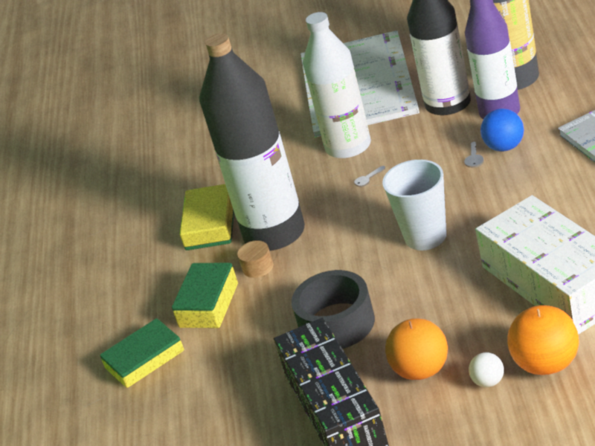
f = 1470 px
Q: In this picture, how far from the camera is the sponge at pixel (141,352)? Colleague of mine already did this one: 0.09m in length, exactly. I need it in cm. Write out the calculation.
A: True span ~ 9.0 cm, as given
Edges: (111, 372), (172, 332)
Span in pixels = sqrt((172 - 111)**2 + (372 - 332)**2) = 73 px
Distance from the camera = focal length * true span / span in pixels = 1470 * 9.0 / 73 = 181.2 cm
